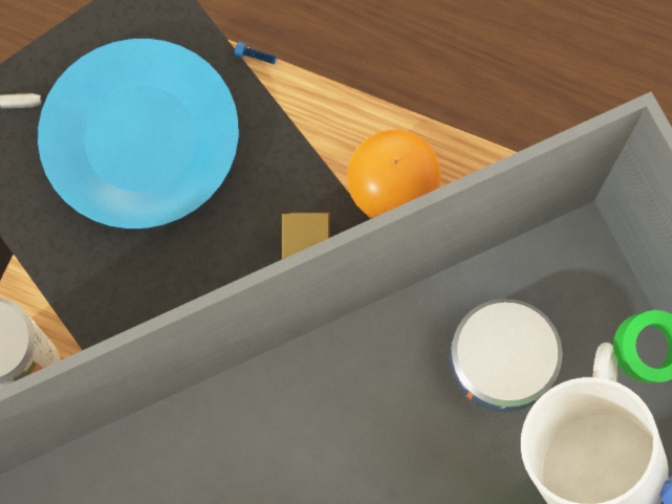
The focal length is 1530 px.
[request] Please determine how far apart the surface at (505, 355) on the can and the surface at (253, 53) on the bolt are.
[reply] around 33.2 centimeters
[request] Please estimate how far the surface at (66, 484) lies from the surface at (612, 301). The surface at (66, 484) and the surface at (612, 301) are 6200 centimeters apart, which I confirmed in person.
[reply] 6200 centimeters can't be right. It looks like about 45.7 centimeters.
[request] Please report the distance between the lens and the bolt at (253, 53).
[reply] around 128.1 centimeters
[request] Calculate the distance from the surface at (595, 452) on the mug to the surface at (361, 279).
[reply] around 21.2 centimeters
